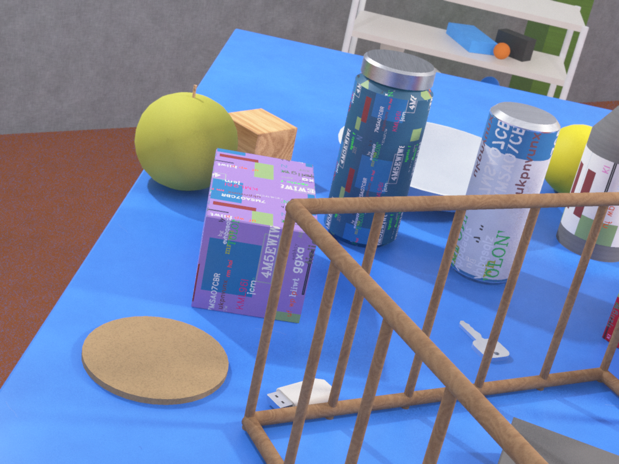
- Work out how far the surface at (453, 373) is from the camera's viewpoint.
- 392 millimetres
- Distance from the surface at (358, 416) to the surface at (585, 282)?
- 427 millimetres
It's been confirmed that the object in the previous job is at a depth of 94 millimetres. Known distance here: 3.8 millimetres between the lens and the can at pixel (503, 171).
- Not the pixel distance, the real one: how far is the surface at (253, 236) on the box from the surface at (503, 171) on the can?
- 207 millimetres
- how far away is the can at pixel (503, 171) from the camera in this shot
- That 3.8 millimetres doesn't fit this picture. I'd estimate 747 millimetres.
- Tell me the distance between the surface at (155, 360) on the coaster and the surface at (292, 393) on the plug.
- 84 millimetres
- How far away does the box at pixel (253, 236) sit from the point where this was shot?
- 652 millimetres
